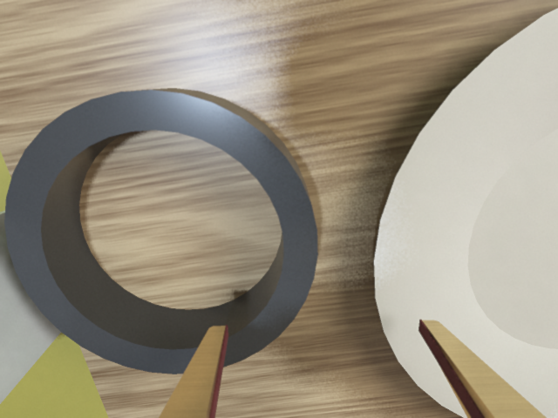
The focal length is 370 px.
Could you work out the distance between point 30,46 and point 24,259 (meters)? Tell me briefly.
That's roughly 0.069 metres.
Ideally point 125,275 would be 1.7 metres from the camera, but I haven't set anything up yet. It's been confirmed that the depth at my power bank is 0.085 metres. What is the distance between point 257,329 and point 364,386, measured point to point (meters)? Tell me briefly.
The distance is about 0.071 metres.
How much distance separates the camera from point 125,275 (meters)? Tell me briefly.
Roughly 0.148 metres.
